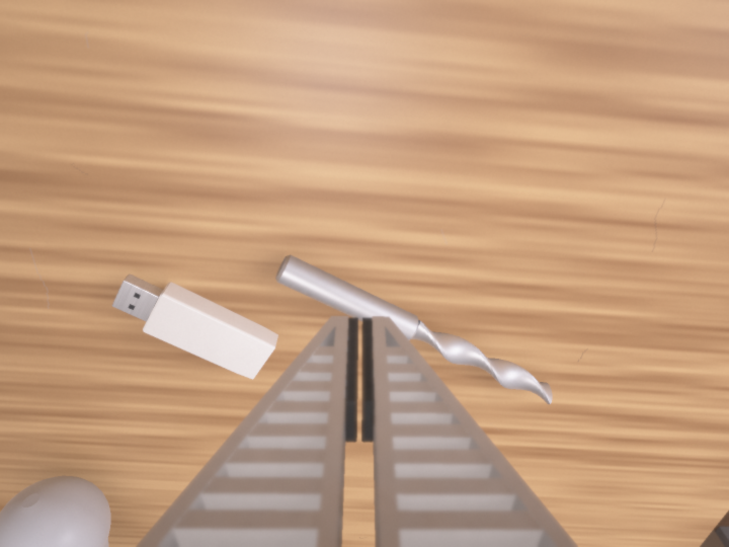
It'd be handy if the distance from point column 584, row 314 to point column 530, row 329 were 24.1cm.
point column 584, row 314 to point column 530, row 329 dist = 1.9cm
